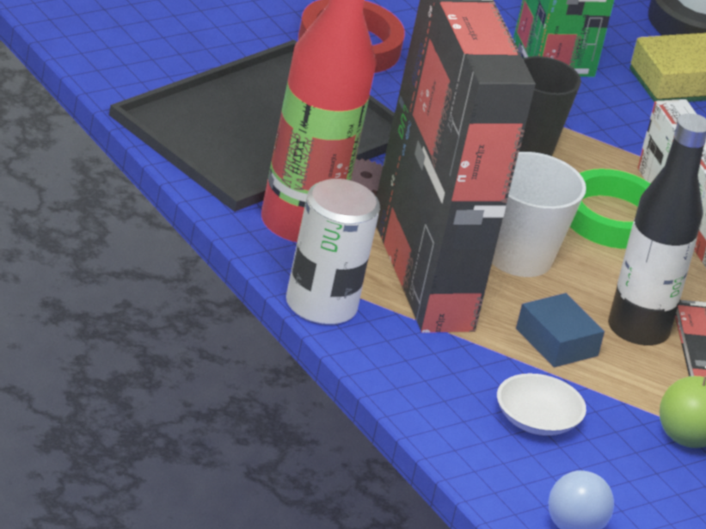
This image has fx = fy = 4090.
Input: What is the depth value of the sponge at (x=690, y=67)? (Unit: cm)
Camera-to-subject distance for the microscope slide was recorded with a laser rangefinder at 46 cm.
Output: approx. 414 cm
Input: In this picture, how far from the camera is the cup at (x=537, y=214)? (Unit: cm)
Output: approx. 379 cm
